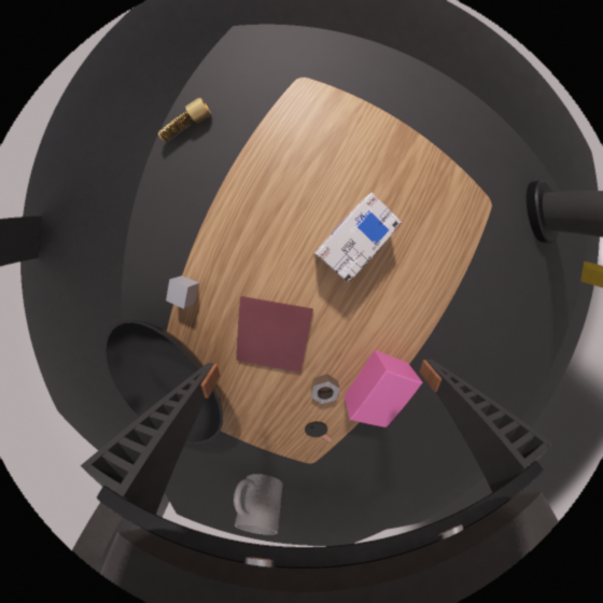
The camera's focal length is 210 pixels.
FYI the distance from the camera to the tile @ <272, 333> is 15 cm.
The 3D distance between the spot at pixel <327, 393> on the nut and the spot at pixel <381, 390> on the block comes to 4.9 cm.
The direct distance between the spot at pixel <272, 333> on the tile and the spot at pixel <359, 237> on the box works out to 8.8 cm.
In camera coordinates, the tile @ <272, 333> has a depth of 15 cm.
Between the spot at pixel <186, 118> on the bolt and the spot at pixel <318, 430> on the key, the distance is 29.2 cm.
